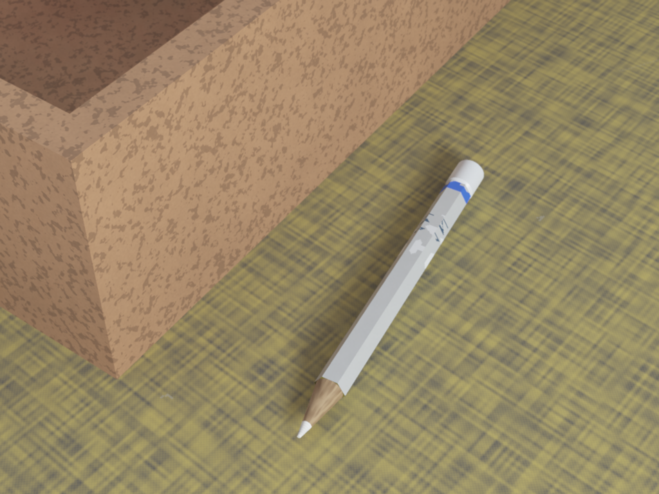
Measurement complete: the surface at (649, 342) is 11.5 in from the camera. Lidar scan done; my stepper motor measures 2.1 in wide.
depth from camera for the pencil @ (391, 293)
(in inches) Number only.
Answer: 11.5
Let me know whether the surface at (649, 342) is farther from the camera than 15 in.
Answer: no
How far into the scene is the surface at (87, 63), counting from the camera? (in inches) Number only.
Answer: 14.5
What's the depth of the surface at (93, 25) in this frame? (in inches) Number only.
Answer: 15.1
